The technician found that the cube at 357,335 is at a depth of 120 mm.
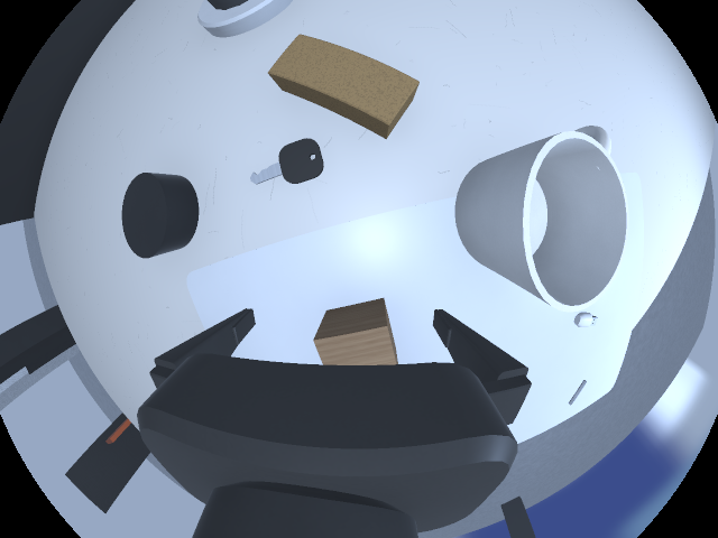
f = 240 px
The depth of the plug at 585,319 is 141 mm.
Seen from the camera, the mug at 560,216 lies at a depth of 117 mm.
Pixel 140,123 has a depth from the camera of 130 mm.
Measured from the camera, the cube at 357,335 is 120 mm away.
